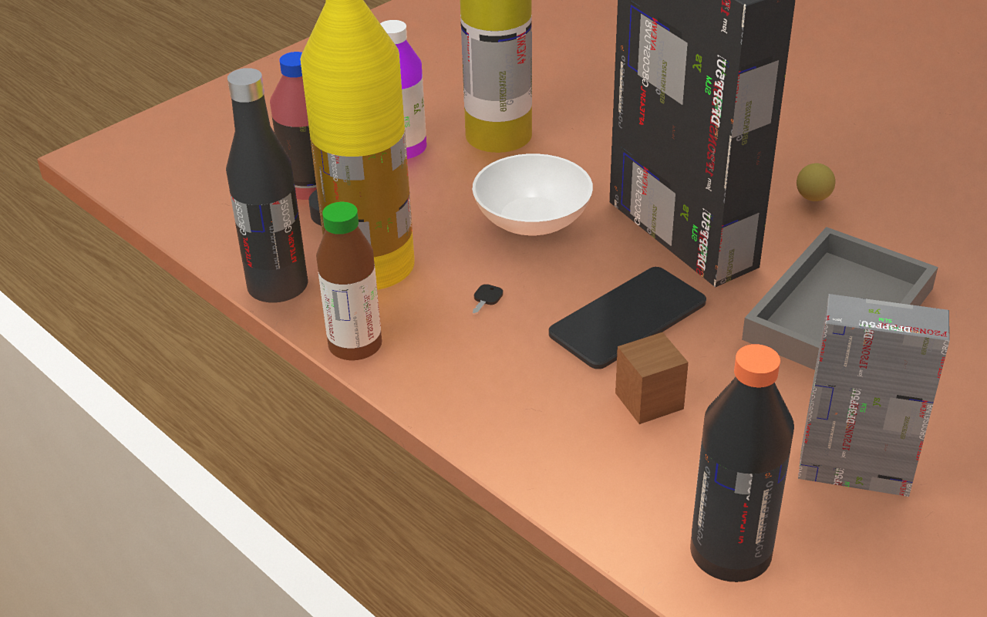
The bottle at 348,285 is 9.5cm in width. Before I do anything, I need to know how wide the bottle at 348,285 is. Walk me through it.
Real size ≈ 9.5 cm, as given
No estimate is needed, so the answer is 9.5 cm.
